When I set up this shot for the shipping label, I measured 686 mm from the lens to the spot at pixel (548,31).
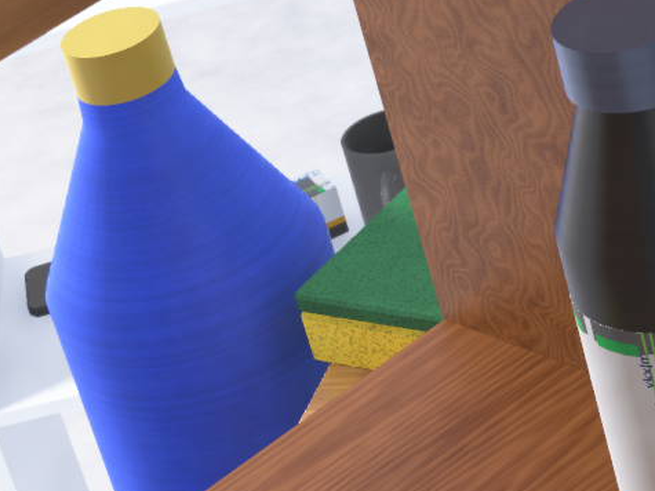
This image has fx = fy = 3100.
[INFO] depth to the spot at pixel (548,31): 686 mm
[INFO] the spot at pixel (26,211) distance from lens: 3261 mm
